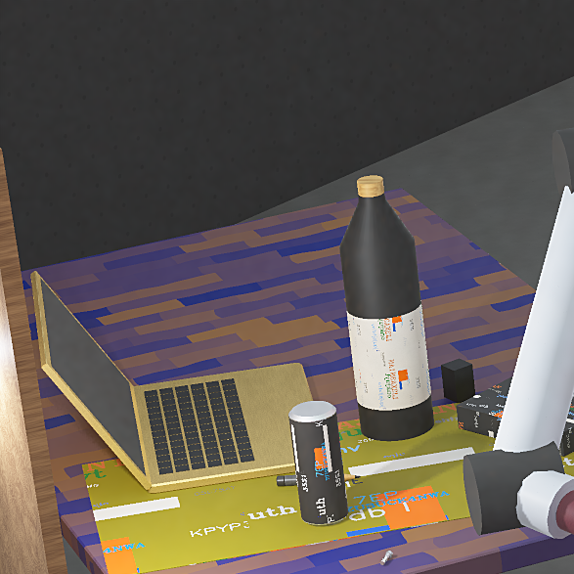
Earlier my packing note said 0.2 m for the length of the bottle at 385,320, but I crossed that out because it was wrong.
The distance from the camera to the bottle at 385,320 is 4.02 m.
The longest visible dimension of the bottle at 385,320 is 0.32 m.
